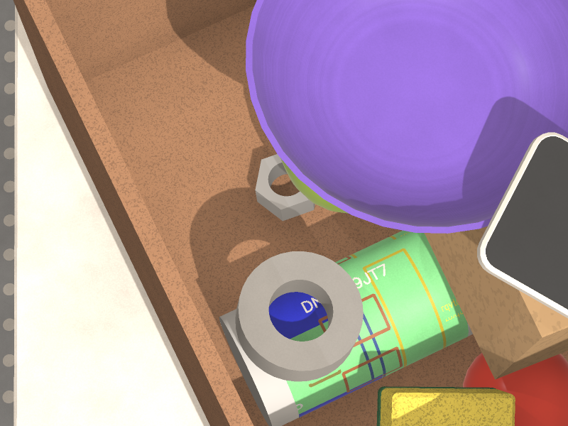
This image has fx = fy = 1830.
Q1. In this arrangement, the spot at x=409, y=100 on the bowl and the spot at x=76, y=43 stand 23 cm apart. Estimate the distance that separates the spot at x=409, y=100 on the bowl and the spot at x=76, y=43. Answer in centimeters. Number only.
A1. 23

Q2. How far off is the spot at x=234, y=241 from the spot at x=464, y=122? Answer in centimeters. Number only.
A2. 19.4

